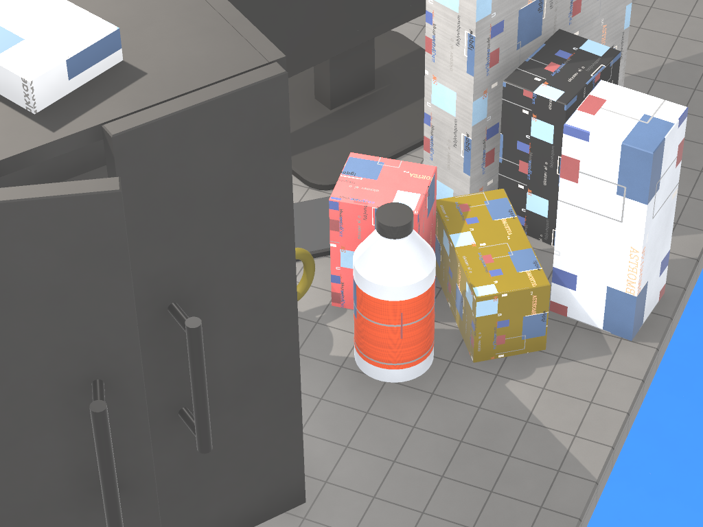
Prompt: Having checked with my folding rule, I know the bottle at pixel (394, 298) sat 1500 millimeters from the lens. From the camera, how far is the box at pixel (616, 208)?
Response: 1515 millimeters

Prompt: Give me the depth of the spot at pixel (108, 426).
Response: 1188 millimeters

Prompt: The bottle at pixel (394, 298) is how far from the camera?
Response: 1500 millimeters

